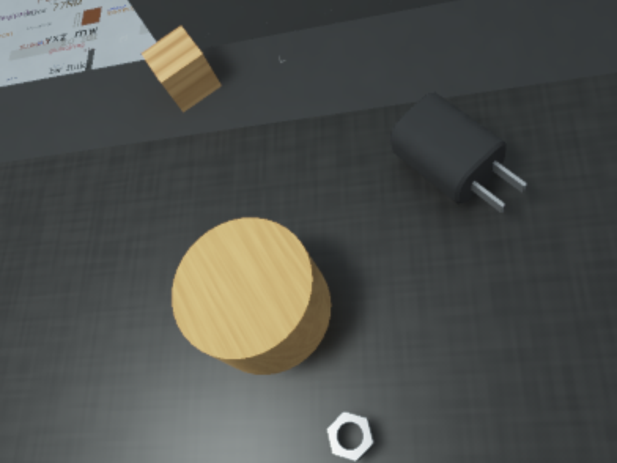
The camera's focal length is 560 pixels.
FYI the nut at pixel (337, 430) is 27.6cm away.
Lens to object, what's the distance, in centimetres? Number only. 27.6
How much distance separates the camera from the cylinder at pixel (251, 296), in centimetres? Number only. 27.8
